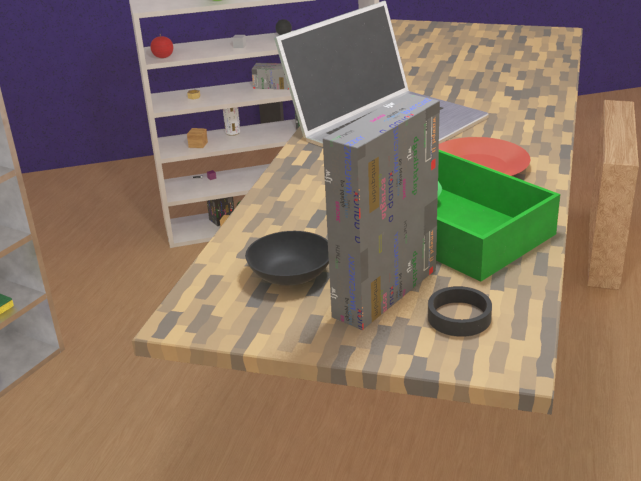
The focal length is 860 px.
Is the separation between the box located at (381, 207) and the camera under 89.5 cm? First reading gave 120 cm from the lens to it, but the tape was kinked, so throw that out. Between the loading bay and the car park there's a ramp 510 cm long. No.
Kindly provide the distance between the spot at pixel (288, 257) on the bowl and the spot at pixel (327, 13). 254.8 cm.
